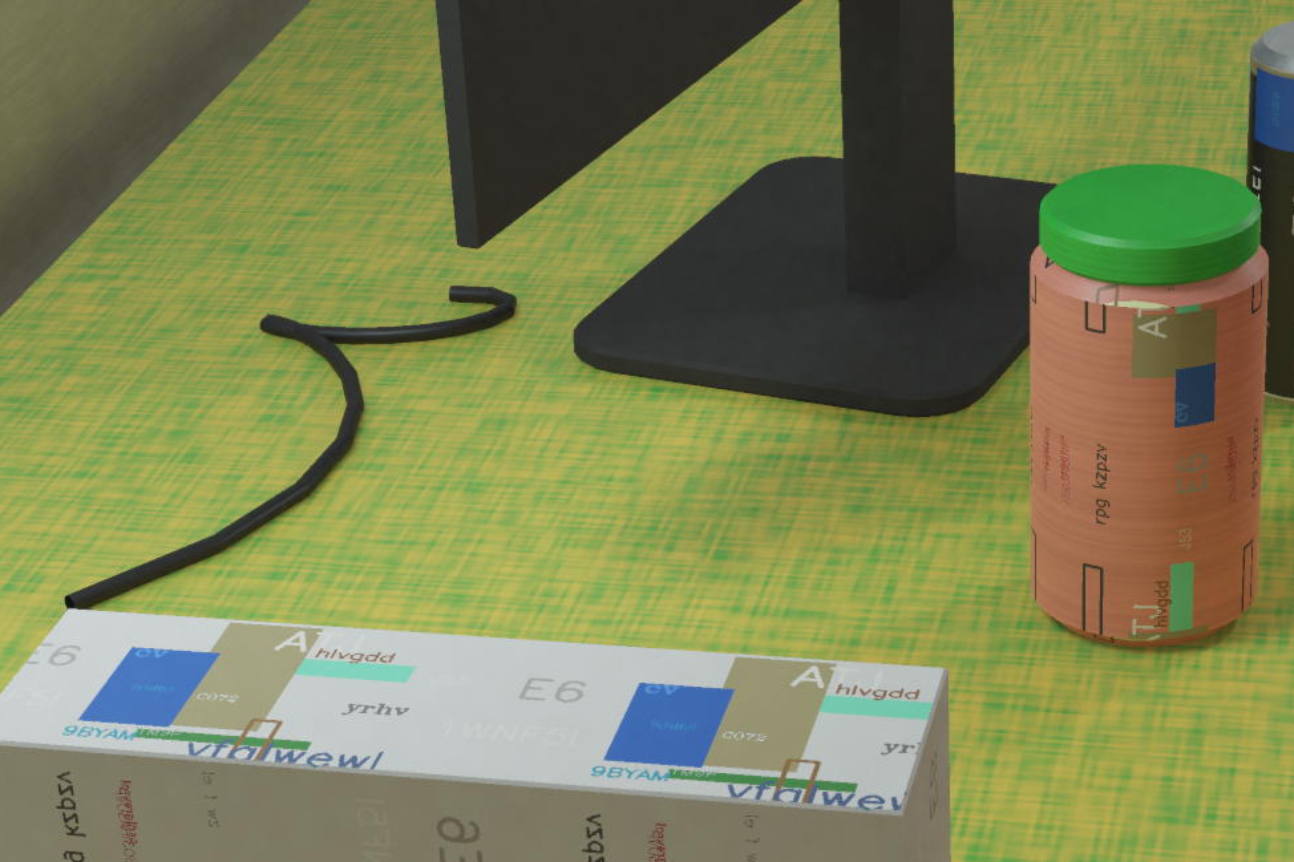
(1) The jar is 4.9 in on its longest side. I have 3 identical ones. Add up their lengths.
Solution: 14.7 in
